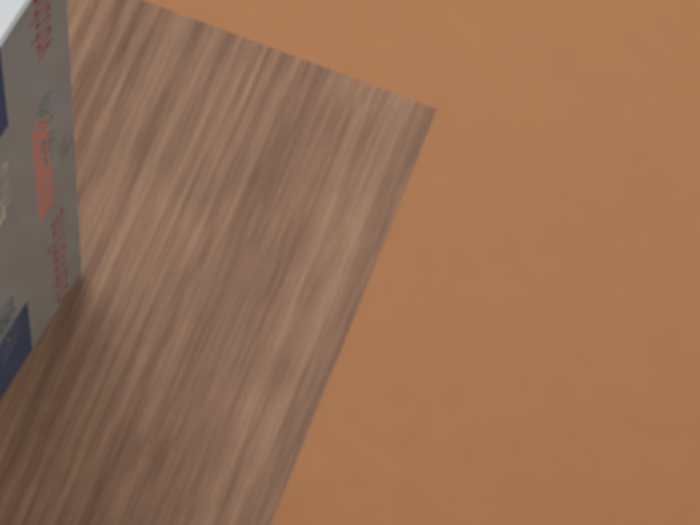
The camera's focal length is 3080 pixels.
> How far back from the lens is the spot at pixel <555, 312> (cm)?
around 85.3 cm
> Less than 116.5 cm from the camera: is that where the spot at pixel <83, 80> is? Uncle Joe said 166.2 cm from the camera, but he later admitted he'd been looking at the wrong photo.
yes
